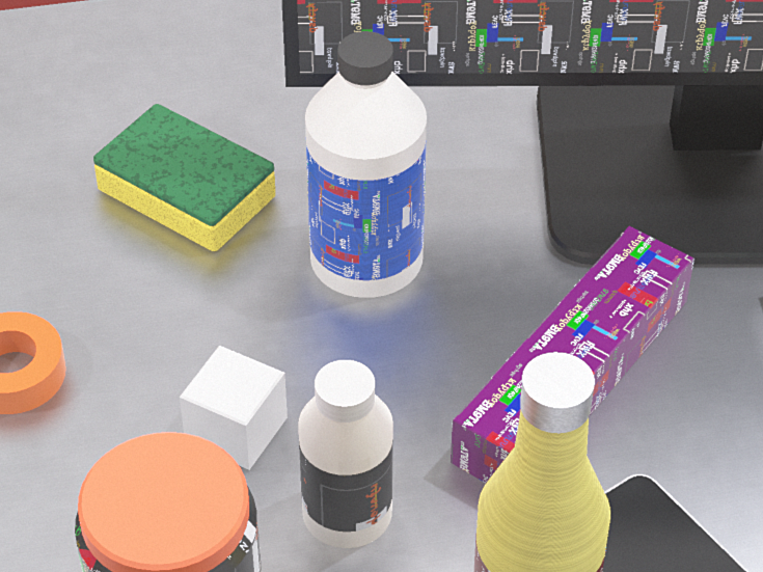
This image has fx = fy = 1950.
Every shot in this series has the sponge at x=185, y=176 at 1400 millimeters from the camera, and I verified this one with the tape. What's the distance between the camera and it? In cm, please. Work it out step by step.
Depth ~ 140.0 cm (given)
There's nothing to calculate: the depth is 140.0 cm.
